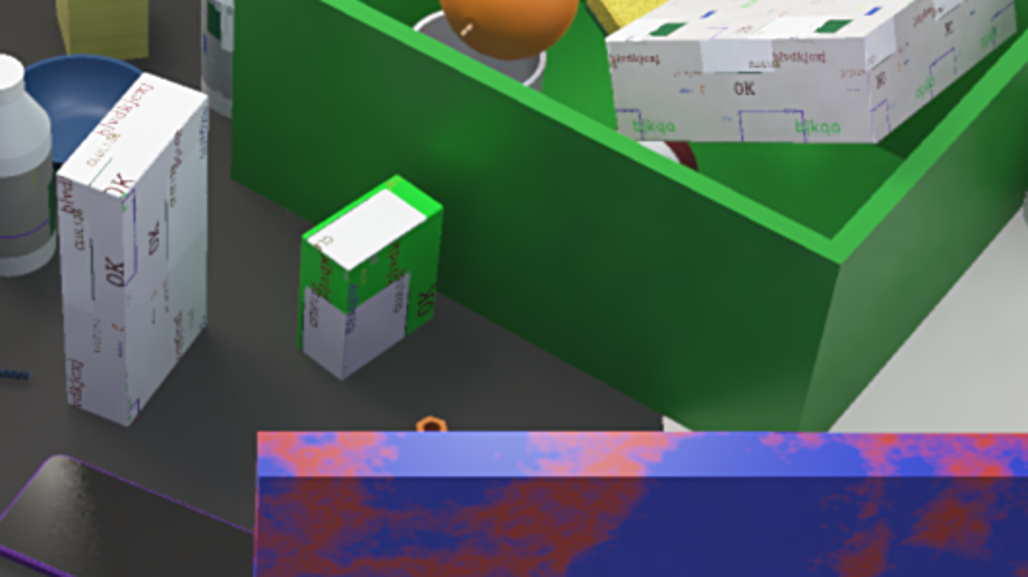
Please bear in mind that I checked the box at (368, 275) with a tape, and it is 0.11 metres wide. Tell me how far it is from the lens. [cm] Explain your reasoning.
Physical size = 11.0 cm (given)
Edge pixels: (298, 324), (440, 226)
Apparent size = sqrt((440 - 298)^2 + (324 - 226)^2) = 173 px
Focal length: about 2600 px
Depth = focal length * physical size / apparent size = 2600 * 11.0 / 173 = 165.3 cm
